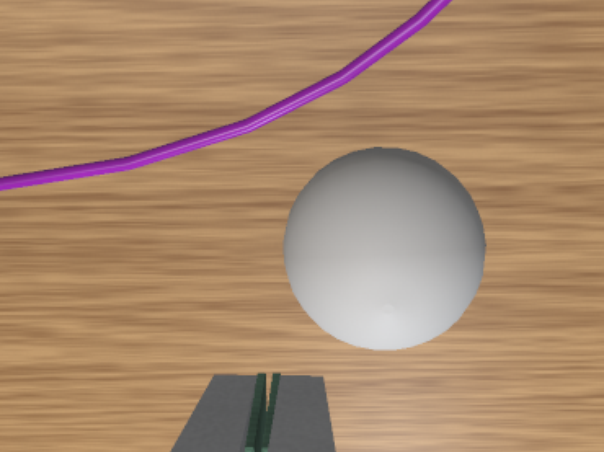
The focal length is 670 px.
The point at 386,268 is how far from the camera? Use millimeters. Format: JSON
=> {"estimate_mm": 163}
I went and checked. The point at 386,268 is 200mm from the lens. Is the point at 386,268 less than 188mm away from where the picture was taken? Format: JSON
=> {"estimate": false}
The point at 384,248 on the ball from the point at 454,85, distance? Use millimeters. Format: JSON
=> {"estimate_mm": 76}
